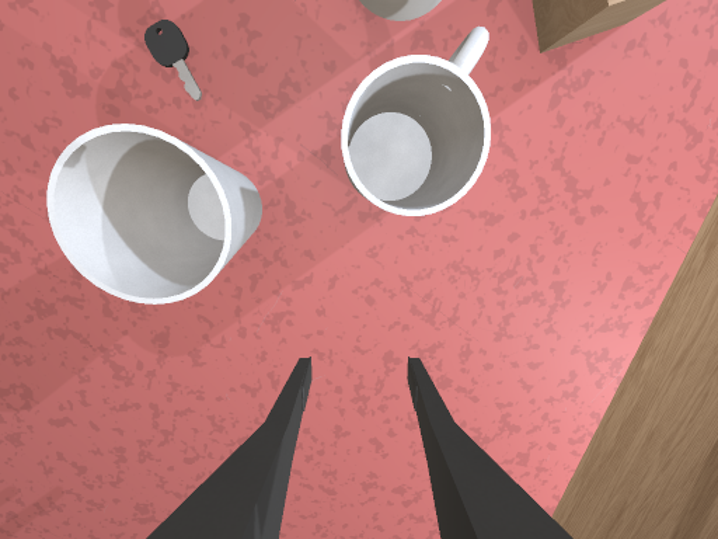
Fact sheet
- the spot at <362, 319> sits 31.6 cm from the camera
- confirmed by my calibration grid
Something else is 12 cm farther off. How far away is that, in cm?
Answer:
43.6 cm
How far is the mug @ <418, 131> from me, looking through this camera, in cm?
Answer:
about 26.9 cm
